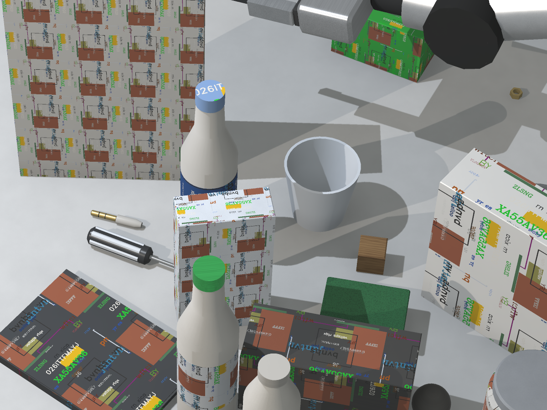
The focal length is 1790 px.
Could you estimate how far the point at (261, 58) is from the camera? 2.14 metres.
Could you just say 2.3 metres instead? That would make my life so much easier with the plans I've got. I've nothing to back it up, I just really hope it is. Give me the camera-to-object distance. 2.14 metres.
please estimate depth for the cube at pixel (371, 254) 1.92 metres.
